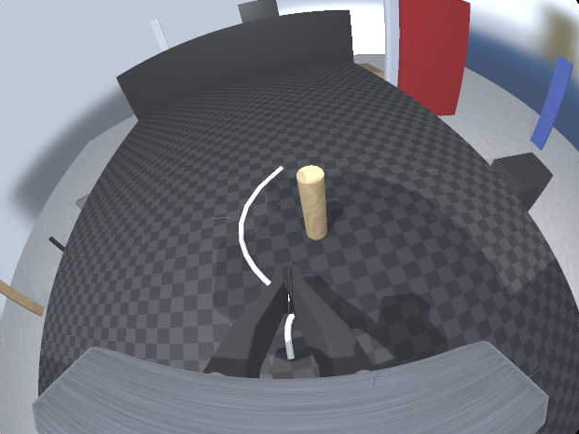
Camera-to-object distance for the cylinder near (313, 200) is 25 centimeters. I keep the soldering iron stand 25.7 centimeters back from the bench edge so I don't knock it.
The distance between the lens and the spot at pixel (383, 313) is 23.5 centimeters.
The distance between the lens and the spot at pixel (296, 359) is 21.9 centimeters.
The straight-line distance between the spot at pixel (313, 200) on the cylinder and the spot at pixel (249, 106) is 54.5 centimeters.
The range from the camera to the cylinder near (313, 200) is 25 centimeters.
